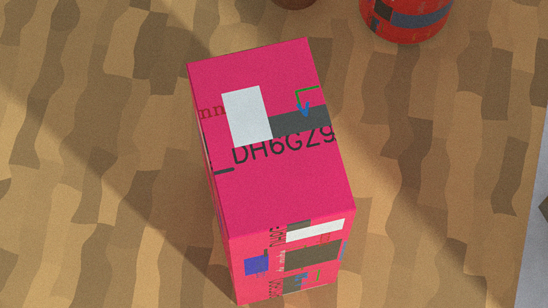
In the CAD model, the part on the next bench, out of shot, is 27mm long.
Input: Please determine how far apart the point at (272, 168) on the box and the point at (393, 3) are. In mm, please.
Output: 205mm
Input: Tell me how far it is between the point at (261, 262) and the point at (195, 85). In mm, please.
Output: 106mm
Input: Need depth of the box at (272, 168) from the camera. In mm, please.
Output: 499mm
